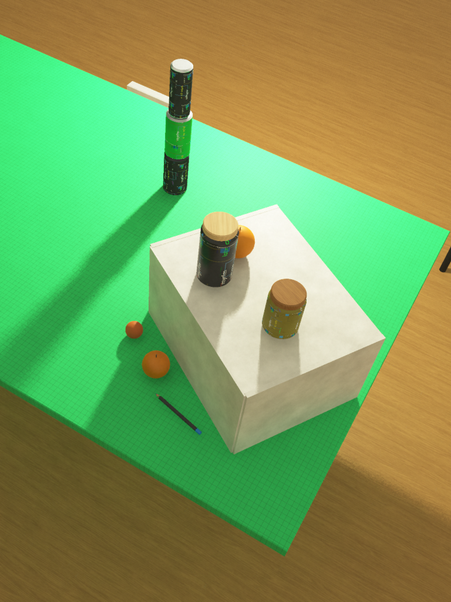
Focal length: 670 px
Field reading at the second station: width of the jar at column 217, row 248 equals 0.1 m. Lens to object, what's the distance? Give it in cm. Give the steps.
Real size ≈ 10.0 cm (given)
Edges: (199, 246), (235, 252)
Size in the image = √((235 − 199)² + (252 − 246)²) = 36 px
Depth = focal length × real size / size in the image = 670 × 10.0 / 36 = 186.1 cm
